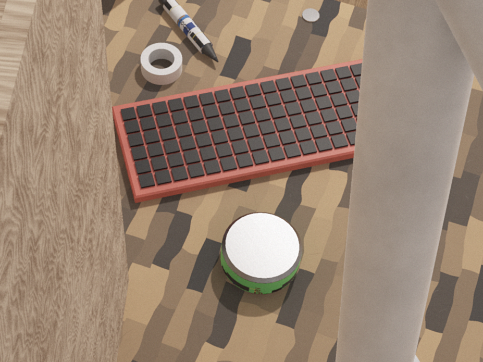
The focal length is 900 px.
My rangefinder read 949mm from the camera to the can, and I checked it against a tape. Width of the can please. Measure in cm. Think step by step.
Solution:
Depth = 94.9 cm (your figure)
Edge pixels: (221, 245), (299, 260)
Apparent span = √((299 − 221)² + (260 − 245)²) = 79 px
Actual span = depth × apparent span / focal length = 94.9 × 79 / 900 = 8.3 cm
